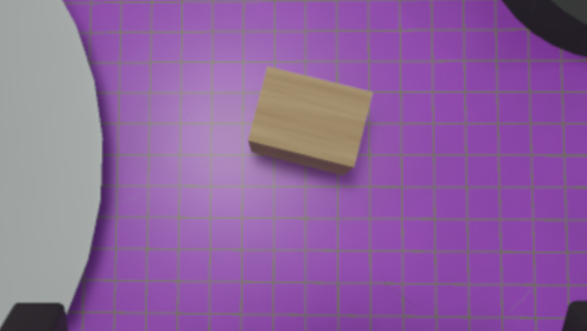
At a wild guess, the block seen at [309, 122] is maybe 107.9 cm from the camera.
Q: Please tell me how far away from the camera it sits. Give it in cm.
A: 20
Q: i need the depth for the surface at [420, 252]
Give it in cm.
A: 22.7
